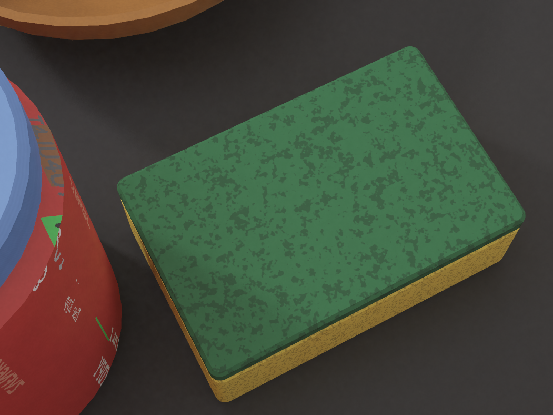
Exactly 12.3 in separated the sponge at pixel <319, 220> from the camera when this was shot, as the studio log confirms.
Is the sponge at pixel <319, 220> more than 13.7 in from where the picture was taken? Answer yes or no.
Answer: no
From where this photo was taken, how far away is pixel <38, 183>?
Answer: 9.2 in
